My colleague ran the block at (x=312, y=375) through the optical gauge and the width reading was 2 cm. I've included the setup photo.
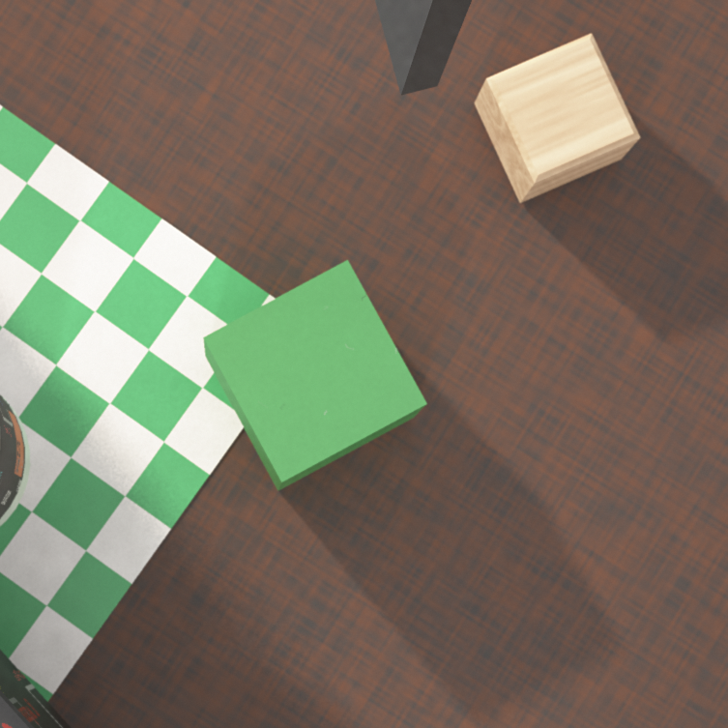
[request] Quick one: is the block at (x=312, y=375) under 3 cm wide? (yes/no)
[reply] yes
